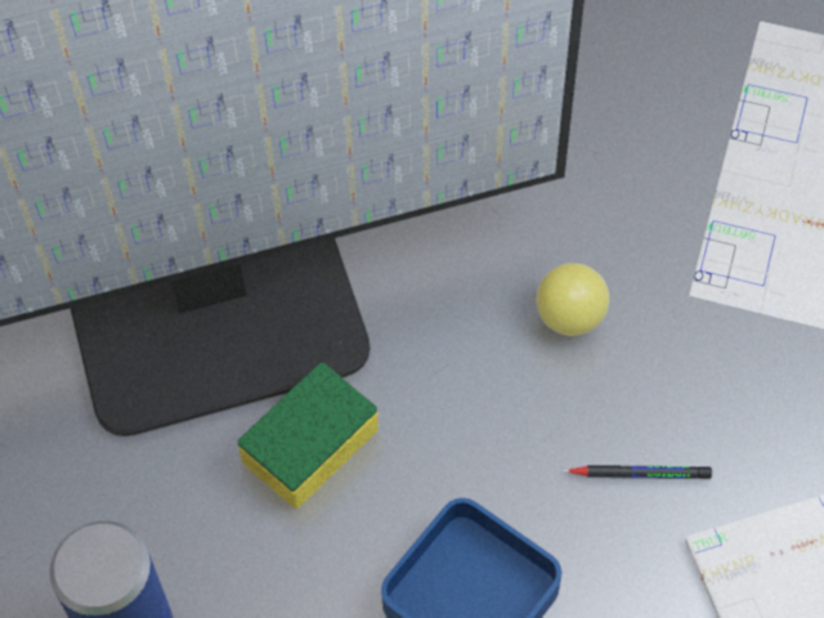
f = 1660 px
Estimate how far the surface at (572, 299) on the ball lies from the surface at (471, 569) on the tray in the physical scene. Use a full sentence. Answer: A straight line from the surface at (471, 569) on the tray to the surface at (572, 299) on the ball would be 0.221 m long.
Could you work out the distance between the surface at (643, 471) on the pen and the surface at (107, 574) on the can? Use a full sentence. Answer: The direct distance between the surface at (643, 471) on the pen and the surface at (107, 574) on the can works out to 0.407 m.
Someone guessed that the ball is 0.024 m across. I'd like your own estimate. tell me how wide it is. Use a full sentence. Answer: The true width of the ball is 0.054 m.
